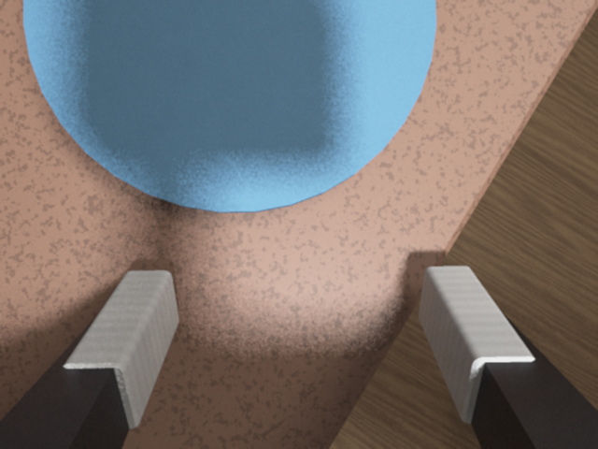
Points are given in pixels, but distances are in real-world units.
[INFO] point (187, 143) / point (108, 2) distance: 1.5 in
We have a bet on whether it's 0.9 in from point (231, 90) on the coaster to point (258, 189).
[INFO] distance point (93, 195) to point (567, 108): 46.1 in
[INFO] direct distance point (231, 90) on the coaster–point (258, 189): 1 in
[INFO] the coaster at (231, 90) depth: 3.9 in
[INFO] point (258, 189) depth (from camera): 3.9 in
